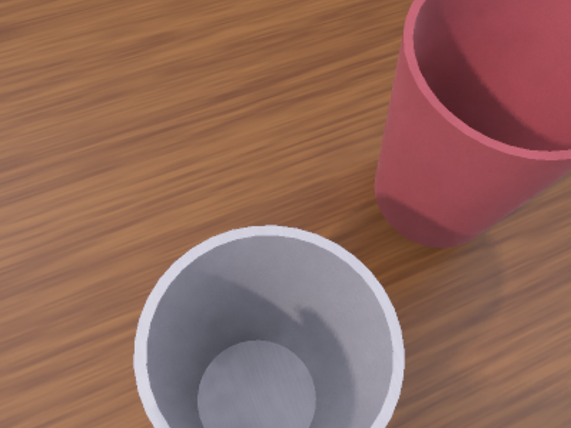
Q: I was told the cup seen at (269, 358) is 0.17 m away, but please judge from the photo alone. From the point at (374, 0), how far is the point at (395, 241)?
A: About 0.13 m, straight-line.
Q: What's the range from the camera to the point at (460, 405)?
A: 0.23 m from the camera.
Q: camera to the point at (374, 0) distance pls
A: It's roughly 0.32 m from the lens.
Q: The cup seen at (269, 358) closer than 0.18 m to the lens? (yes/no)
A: No.
